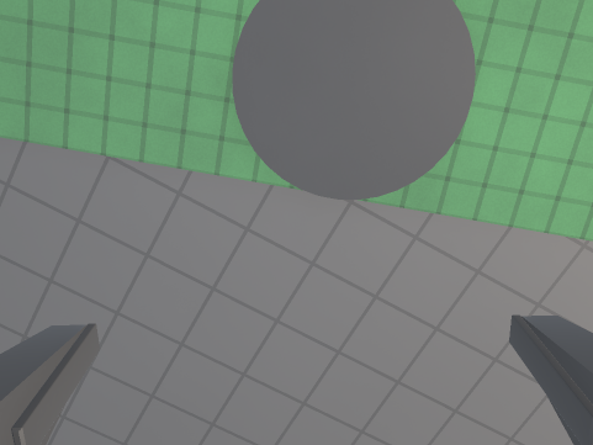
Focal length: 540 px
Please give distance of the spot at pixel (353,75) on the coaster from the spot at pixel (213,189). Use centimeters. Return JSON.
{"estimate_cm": 7.3}
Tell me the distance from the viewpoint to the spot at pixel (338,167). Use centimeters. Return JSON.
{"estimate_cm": 21.5}
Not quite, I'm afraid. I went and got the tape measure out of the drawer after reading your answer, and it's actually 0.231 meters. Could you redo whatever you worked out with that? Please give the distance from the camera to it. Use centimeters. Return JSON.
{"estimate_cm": 23.1}
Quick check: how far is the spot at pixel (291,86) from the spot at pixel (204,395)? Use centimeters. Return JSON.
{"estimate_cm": 16.1}
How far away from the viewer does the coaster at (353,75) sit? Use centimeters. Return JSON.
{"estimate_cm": 21.9}
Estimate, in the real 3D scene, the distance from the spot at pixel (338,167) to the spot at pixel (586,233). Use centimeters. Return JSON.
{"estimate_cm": 11.7}
